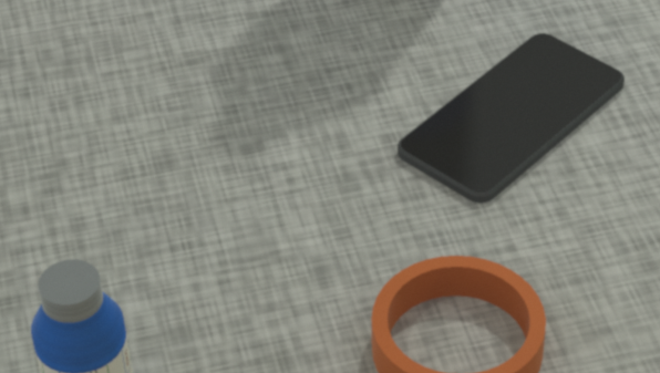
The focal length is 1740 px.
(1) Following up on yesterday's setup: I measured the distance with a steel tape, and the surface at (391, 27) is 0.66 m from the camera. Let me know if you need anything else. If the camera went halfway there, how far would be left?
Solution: 0.33 m
